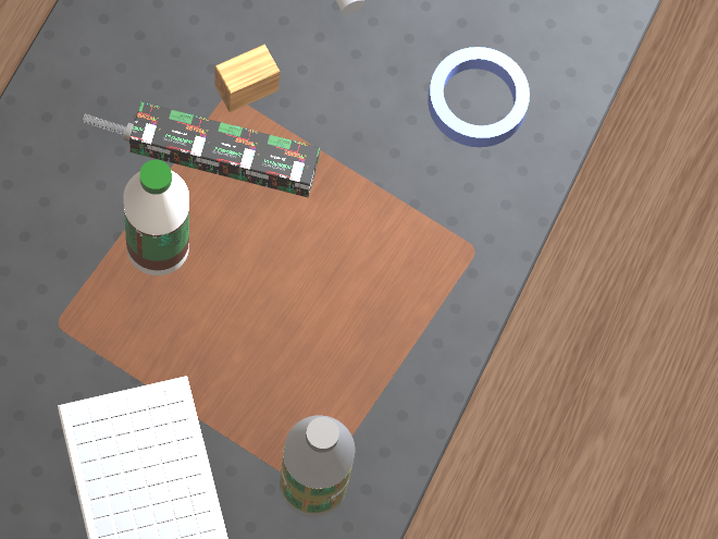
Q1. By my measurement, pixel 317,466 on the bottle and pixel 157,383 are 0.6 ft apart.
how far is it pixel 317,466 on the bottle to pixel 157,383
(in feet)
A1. 0.6 ft

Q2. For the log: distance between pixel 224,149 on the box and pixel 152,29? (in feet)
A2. 0.5 ft

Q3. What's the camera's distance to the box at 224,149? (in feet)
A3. 6.3 ft

